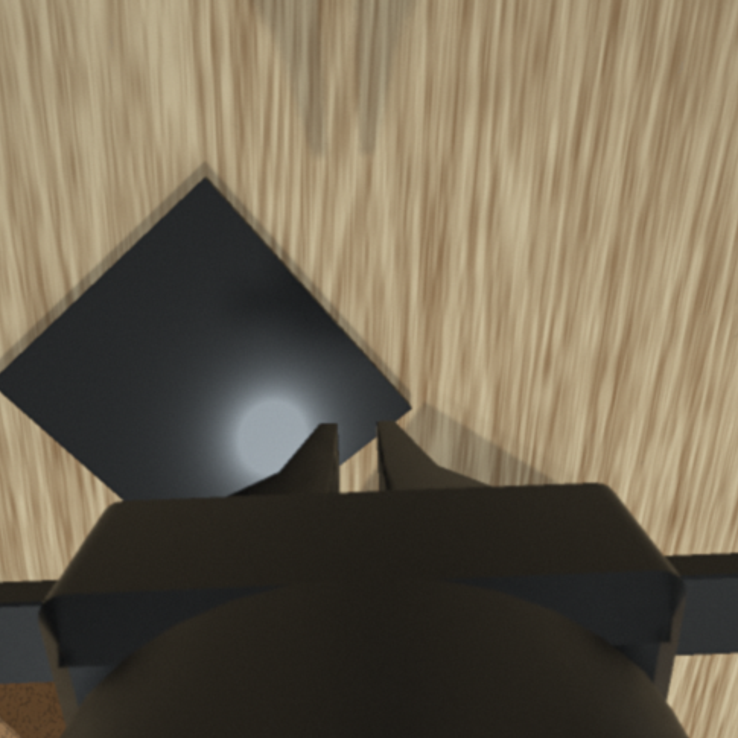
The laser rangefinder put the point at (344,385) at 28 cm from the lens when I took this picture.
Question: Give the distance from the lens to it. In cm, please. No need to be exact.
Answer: 28 cm

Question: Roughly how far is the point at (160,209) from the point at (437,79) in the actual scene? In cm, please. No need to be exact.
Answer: roughly 12 cm

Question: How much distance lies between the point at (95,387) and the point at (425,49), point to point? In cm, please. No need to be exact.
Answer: roughly 20 cm

